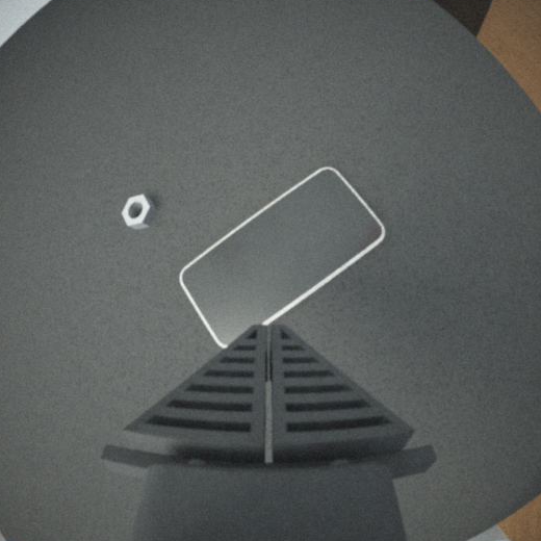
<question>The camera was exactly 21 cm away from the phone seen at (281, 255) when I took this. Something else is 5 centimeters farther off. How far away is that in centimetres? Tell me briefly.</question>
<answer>That comes to 26 centimeters.</answer>
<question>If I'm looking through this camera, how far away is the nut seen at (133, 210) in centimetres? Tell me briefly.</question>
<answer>Depth: 24 centimeters.</answer>
